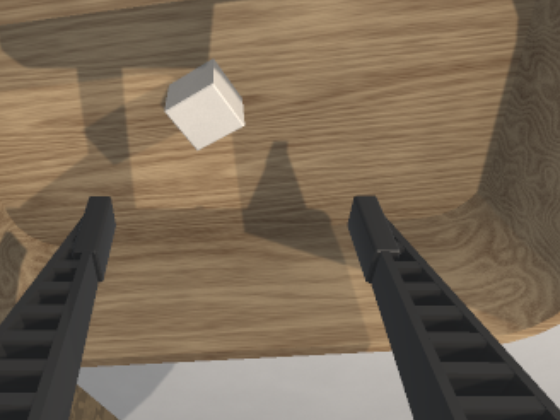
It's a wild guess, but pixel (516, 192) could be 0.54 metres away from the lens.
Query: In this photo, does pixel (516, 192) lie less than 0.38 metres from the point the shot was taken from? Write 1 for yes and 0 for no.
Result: 1
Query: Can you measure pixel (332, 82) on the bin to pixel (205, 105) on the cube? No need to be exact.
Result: 0.06 metres
